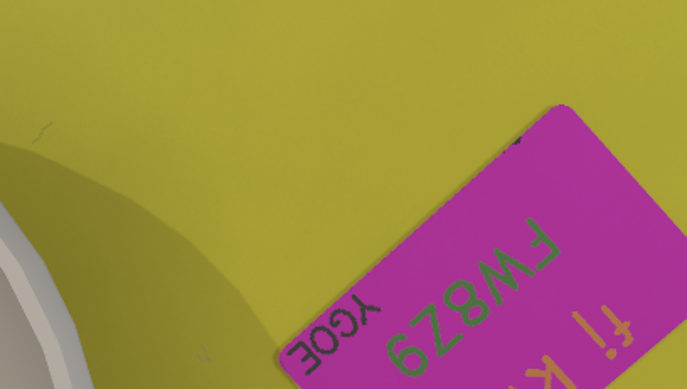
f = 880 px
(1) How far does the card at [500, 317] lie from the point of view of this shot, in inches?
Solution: approximately 7.5 inches
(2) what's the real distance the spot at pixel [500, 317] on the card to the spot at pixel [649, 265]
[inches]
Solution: approximately 1.3 inches
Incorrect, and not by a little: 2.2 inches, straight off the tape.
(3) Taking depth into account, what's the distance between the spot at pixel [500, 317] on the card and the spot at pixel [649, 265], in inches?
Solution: 2.2 inches
